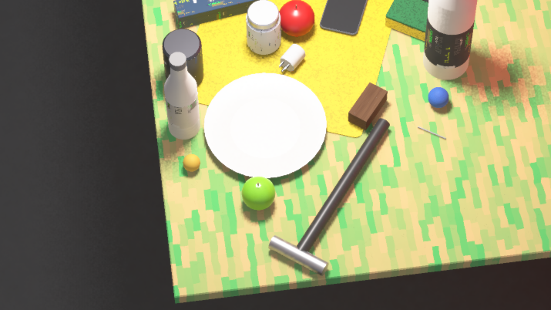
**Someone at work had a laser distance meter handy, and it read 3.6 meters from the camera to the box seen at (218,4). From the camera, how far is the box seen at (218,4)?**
3.6 meters.

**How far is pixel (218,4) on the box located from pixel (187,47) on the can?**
Roughly 0.17 meters.

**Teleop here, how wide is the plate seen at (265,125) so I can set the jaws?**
Roughly 0.23 meters.

